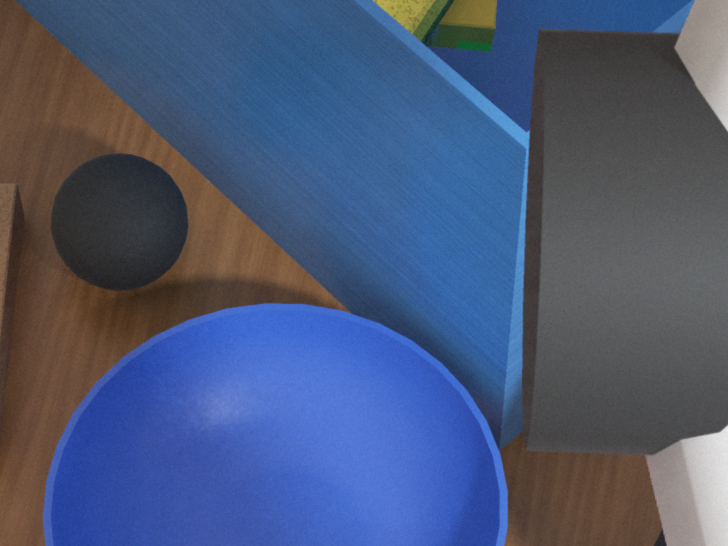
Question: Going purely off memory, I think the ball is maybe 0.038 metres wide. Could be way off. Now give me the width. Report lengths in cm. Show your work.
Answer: Depth ≈ 104.4 cm
Endpoints: (50, 221), (187, 221)
Apparent size = 187 - 50 = 137 px
Focal length ≈ 2560 px
Real size = depth × apparent size / focal length = 104.4 × 137 / 2560 = 5.6 cm
